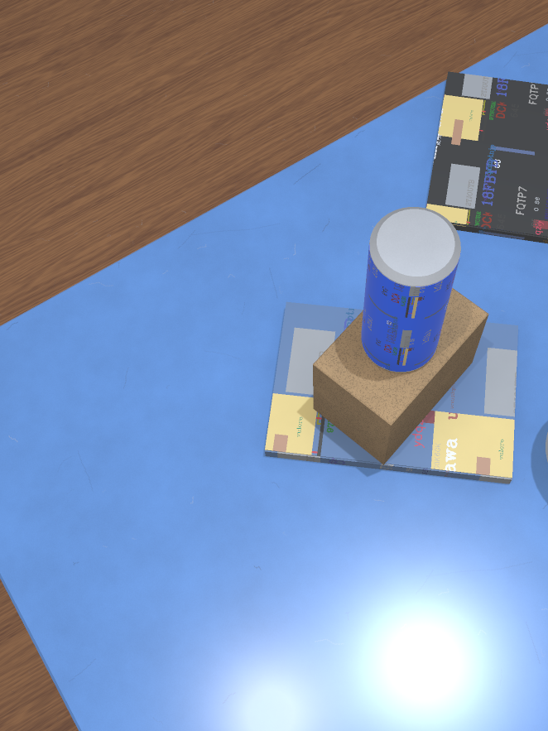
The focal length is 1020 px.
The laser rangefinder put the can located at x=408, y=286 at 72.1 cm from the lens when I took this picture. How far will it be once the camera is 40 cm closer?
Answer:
32.1 cm
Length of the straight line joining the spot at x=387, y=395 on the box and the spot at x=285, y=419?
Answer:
14.3 cm
